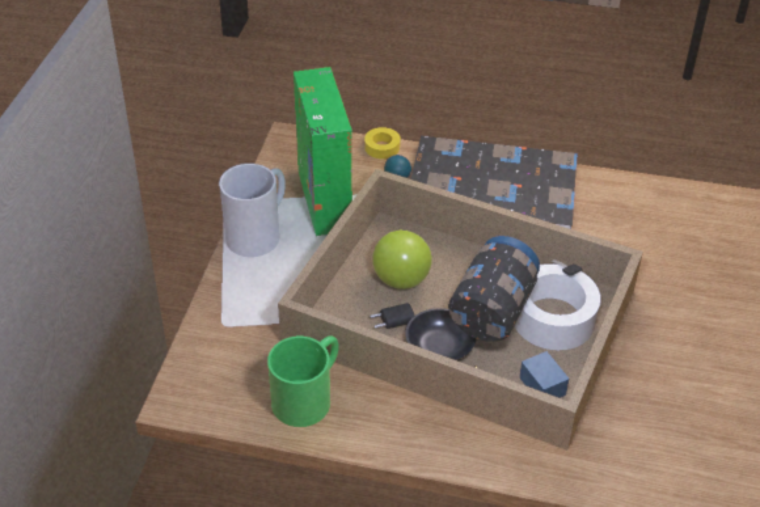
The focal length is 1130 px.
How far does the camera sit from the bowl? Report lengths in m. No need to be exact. approximately 1.5 m
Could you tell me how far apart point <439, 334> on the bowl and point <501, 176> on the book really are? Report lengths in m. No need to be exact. approximately 0.3 m
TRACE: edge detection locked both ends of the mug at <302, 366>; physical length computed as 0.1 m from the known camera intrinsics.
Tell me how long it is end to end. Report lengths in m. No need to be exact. 0.1 m
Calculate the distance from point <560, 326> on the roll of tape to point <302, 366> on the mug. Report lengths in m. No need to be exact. approximately 0.3 m
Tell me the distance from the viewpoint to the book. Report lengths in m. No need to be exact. approximately 1.6 m
